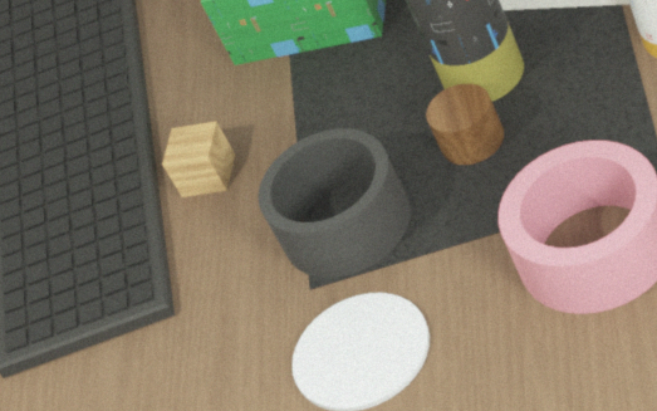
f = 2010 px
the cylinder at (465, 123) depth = 137 centimetres
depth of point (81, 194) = 149 centimetres
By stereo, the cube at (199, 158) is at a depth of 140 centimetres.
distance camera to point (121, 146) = 147 centimetres
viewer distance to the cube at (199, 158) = 140 centimetres
